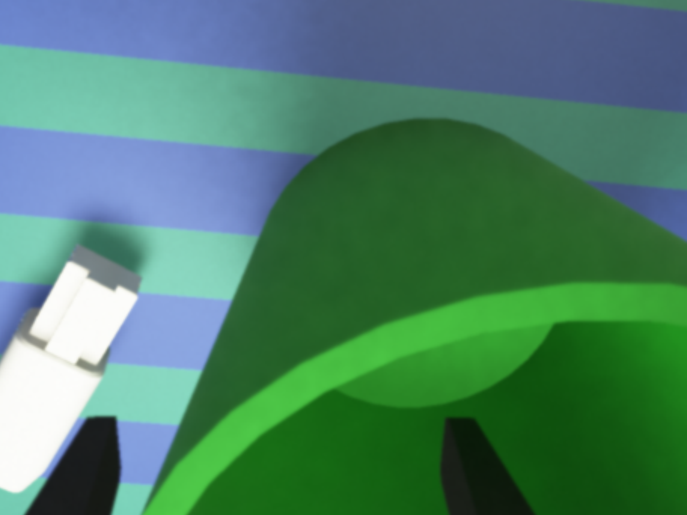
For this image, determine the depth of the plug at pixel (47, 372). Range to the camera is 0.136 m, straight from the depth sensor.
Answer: You said it's 0.136 m.
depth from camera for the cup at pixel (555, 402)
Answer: The depth is 0.141 m.
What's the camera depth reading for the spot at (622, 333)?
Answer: Depth: 0.129 m.
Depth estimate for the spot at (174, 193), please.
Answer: It's 0.137 m away.
